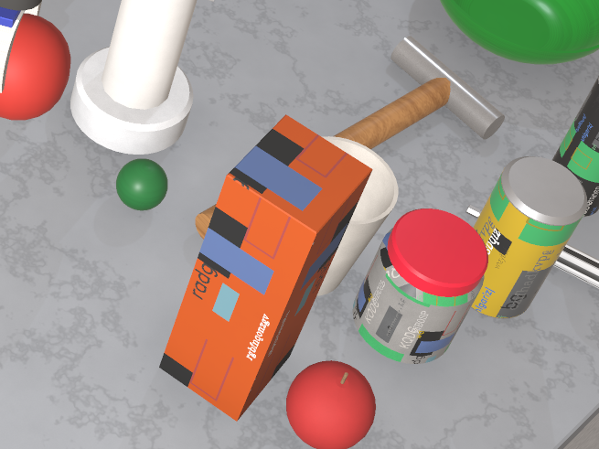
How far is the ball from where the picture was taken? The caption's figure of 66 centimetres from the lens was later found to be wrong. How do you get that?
True span ≈ 3.9 cm
Edge pixels: (116, 184), (167, 184)
Span in pixels = 167 − 116 = 51 px
Focal length ≈ 1640 px
Depth = focal length × true span ÷ span in pixels = 1640 × 3.9 ÷ 51 = 125.4 cm
